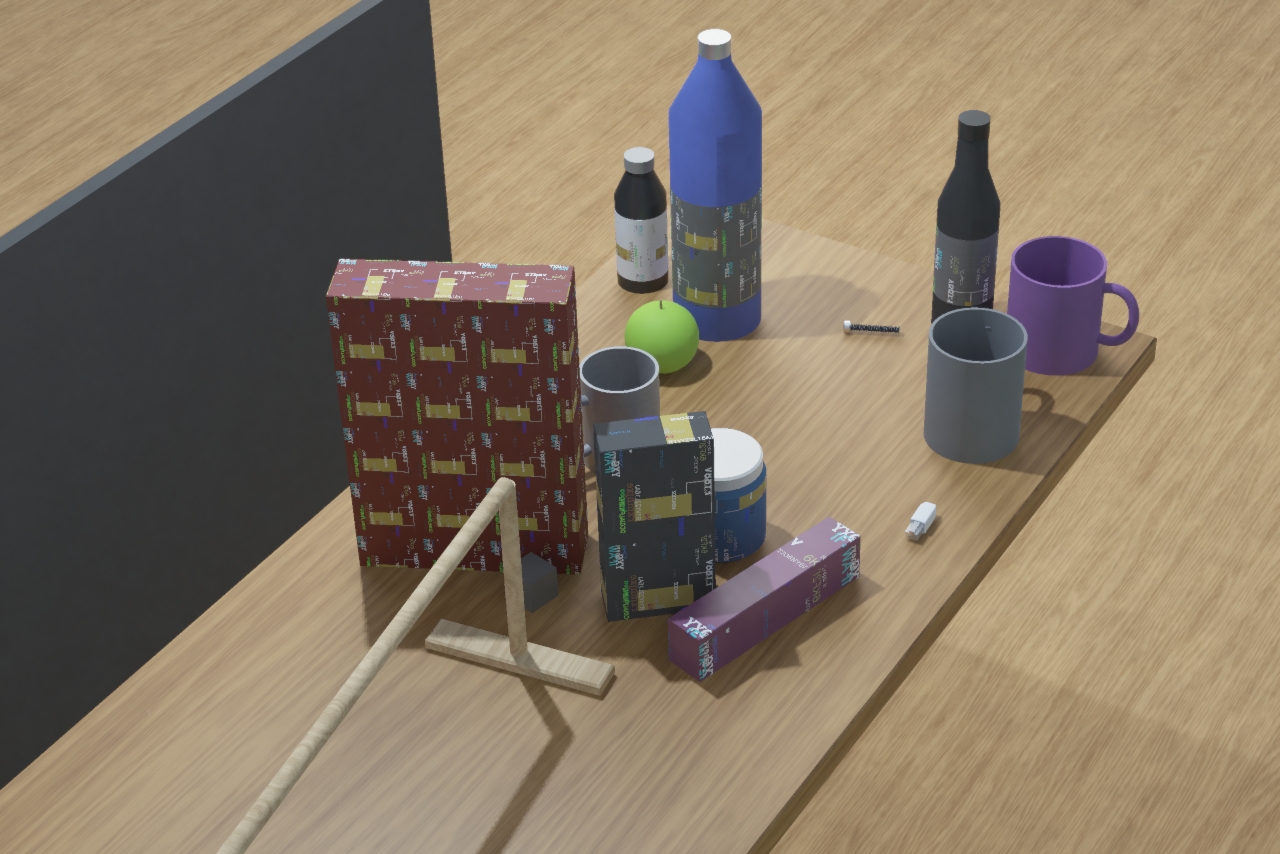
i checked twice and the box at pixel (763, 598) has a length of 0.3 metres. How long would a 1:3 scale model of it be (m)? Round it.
0.1

